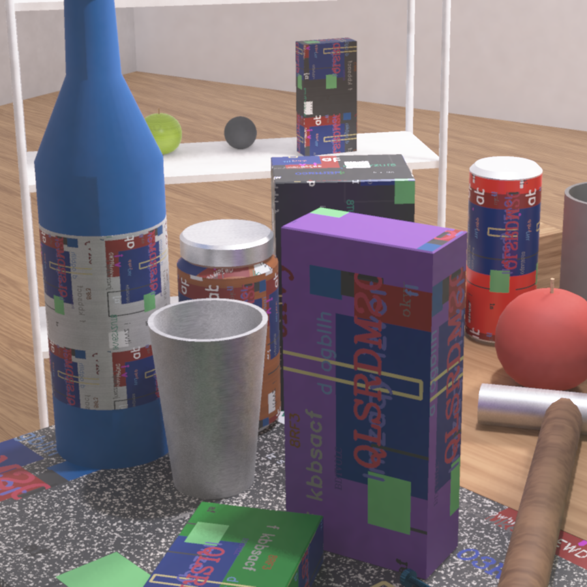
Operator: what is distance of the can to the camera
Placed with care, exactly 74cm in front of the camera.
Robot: 74cm.
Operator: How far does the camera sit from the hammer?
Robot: 59.3cm.
